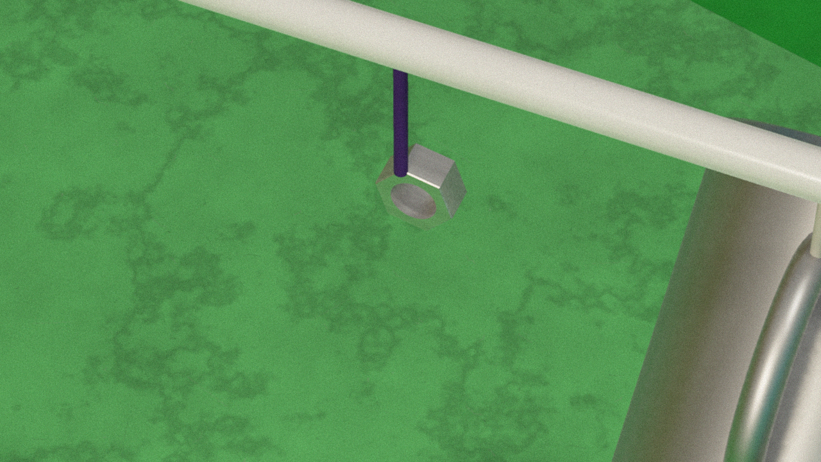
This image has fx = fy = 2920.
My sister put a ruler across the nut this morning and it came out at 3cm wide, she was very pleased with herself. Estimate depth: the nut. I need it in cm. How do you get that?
Physical span = 3.0 cm (from the question)
Edges: (383, 169), (459, 204)
Apparent span = √((459 - 383)² + (204 - 169)²) = 84 px
Distance from the camera = focal length · physical span / apparent span = 2920 · 3.0 / 84 = 104.3 cm
